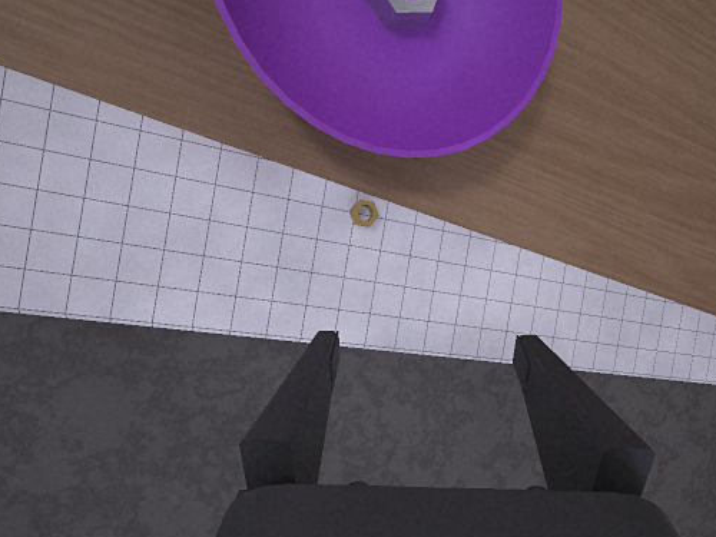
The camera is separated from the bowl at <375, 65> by 222 mm.
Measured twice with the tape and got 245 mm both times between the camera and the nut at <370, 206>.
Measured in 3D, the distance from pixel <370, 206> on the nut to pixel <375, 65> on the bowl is 77 mm.
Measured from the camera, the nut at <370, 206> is 245 mm away.
